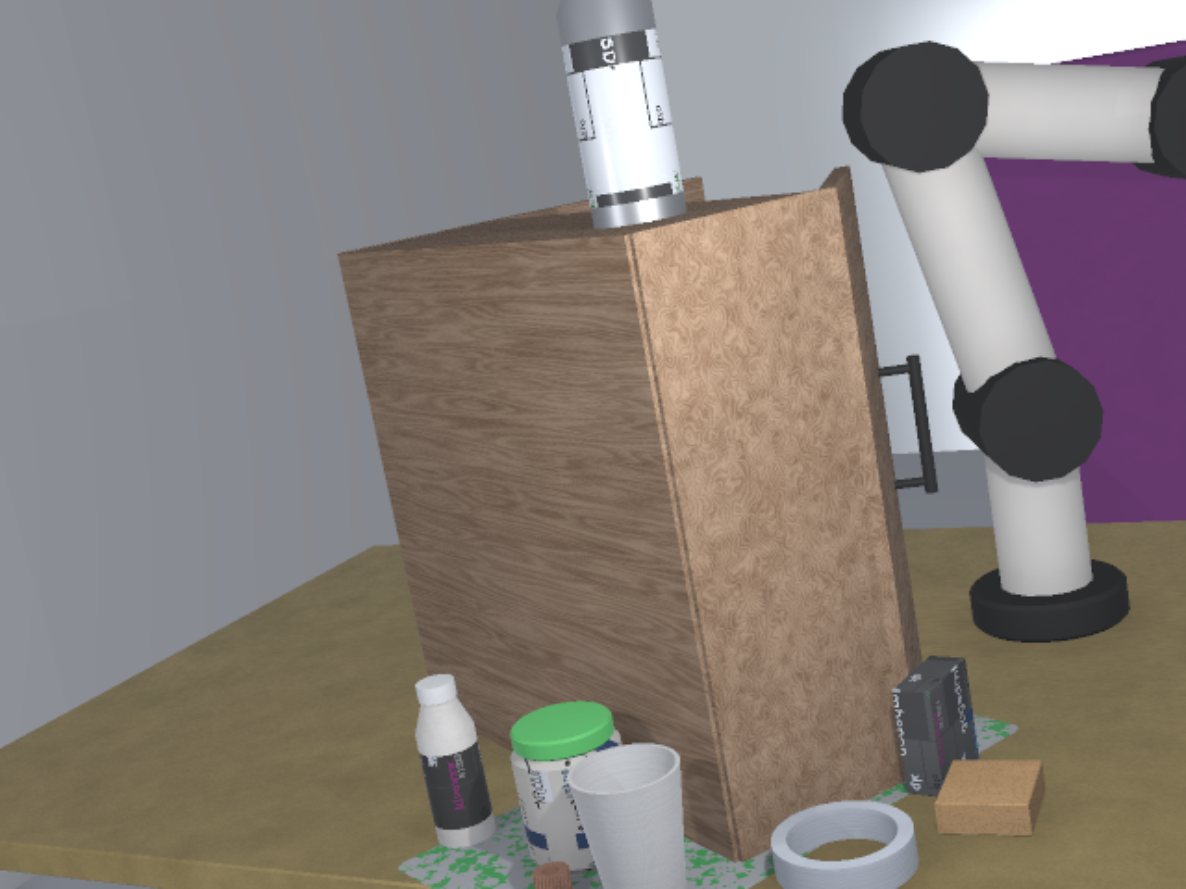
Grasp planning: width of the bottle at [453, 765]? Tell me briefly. Looks like 0.044m.
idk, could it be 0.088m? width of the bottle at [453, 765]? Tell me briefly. 0.044m wide.
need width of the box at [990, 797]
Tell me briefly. It measures about 0.07m.
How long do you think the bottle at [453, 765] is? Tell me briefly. around 0.134m
